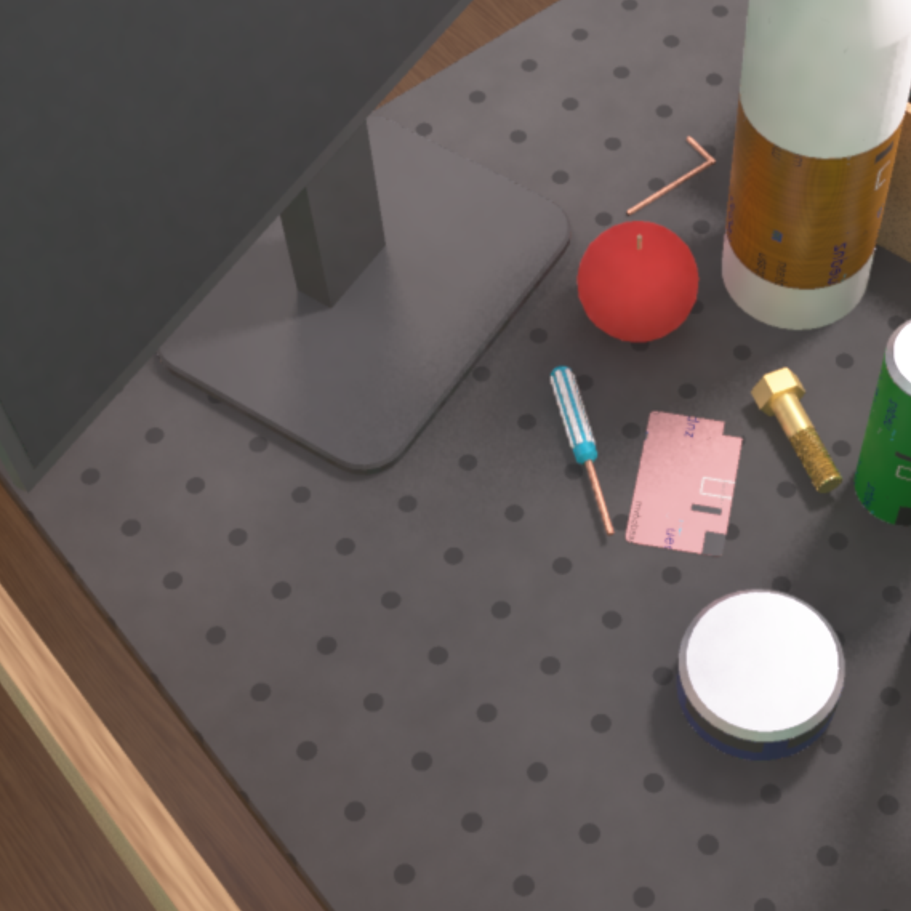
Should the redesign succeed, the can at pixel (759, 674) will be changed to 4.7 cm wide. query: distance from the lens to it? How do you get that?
Physical size ~ 8.4 cm
Opposite edges: (677, 661), (842, 688)
Size in pixels = sqrt((842 - 677)**2 + (688 - 661)**2) = 167 px
Focal length ~ 1840 px
Depth = focal length * physical size / size in pixels = 1840 * 8.4 / 167 = 92.6 cm
